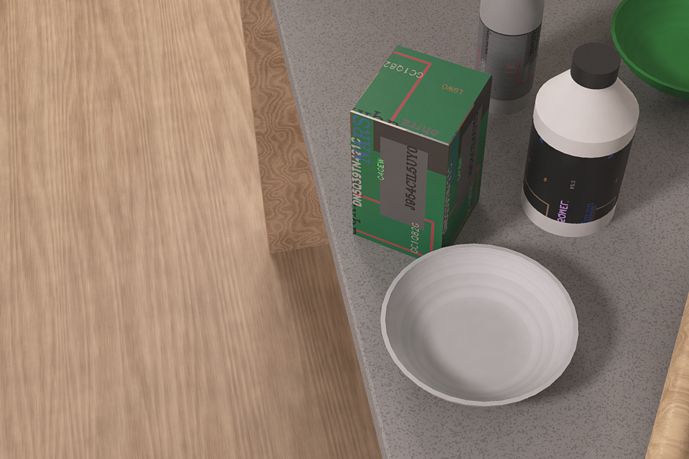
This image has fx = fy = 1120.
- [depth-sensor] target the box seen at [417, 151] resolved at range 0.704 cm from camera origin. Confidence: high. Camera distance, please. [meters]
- 0.704 cm can't be right. It looks like about 0.704m.
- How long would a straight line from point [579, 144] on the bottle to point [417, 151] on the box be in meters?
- 0.108m.
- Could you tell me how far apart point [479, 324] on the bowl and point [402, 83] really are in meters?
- 0.168m.
